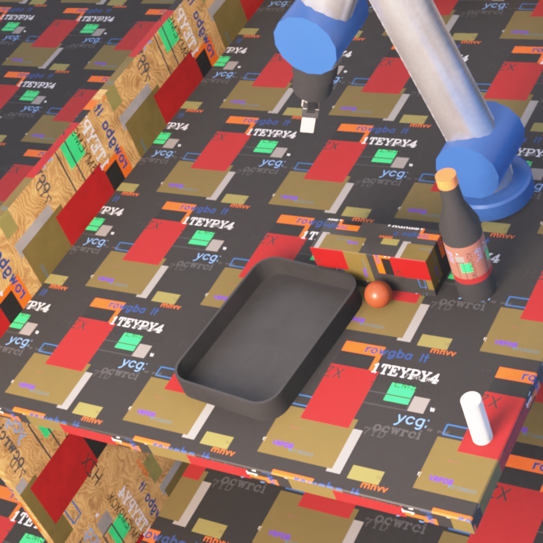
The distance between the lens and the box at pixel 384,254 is 1.95 m.
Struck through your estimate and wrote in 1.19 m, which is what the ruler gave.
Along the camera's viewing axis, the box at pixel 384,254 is 1.19 m out.
